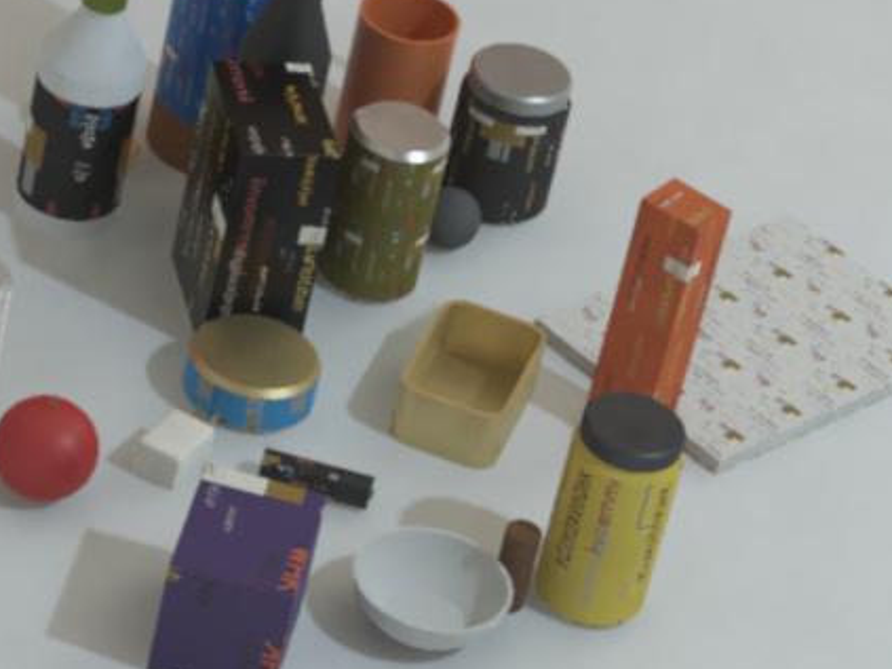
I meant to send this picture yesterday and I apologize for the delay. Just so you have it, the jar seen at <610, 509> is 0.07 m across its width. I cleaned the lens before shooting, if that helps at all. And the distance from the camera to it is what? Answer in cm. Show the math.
Real size = 7.0 cm (given)
Endpoints: (558, 494), (666, 524)
Size in the image = sqrt((666 - 558)**2 + (524 - 494)**2) = 112 px
Focal length ~ 4810 px
Distance from the camera = focal length * real size / size in the image = 4810 * 7.0 / 112 = 300.6 cm
